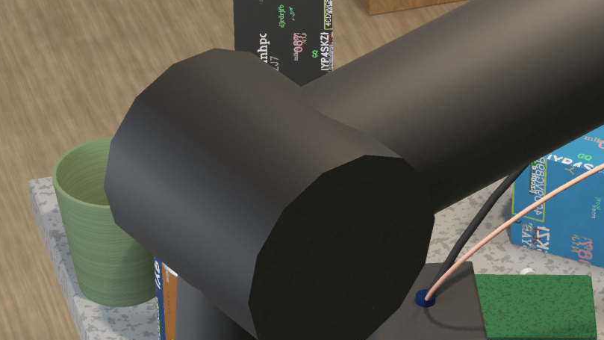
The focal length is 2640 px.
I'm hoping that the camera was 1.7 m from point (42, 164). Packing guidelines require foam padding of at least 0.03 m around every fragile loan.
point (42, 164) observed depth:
3.18 m
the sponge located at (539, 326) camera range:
1.78 m
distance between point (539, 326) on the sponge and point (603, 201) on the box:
0.13 m
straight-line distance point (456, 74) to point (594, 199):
0.67 m
